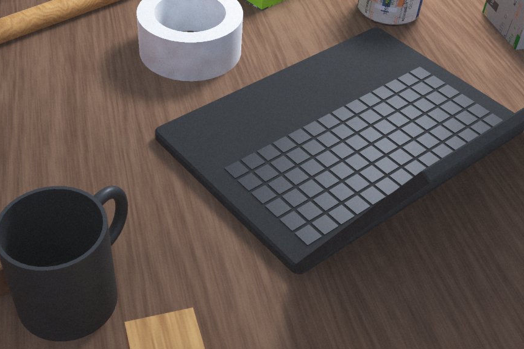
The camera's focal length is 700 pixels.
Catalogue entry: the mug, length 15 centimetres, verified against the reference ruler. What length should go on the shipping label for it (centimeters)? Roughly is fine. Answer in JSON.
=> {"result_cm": 15}
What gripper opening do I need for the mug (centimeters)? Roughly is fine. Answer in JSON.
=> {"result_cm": 10}
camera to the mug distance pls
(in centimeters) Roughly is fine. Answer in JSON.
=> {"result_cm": 72}
